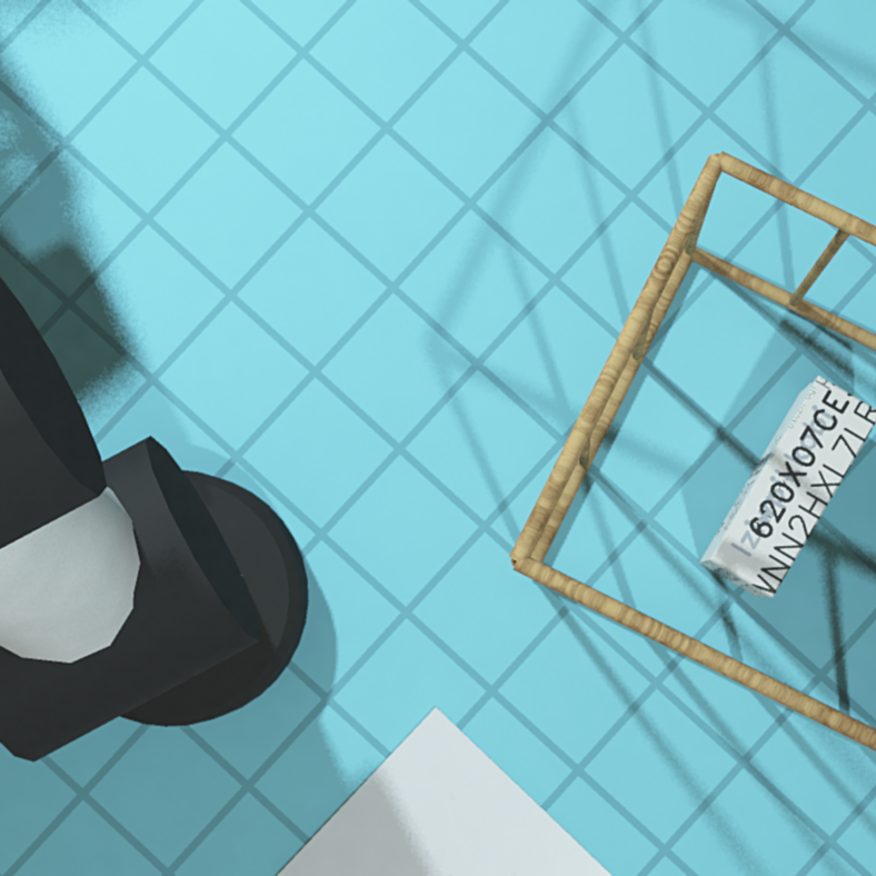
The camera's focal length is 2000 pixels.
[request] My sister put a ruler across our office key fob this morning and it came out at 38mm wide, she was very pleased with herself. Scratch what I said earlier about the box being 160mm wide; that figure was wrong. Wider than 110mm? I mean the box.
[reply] No.
